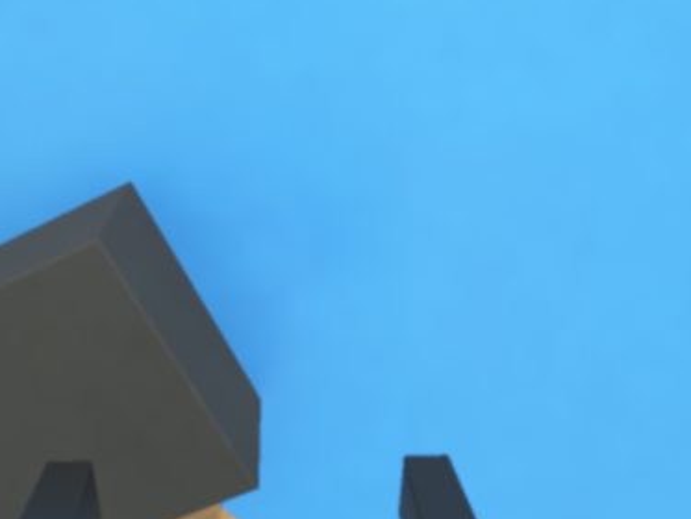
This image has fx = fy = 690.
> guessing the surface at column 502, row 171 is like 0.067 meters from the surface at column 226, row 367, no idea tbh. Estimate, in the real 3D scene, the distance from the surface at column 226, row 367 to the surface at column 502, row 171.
0.092 meters
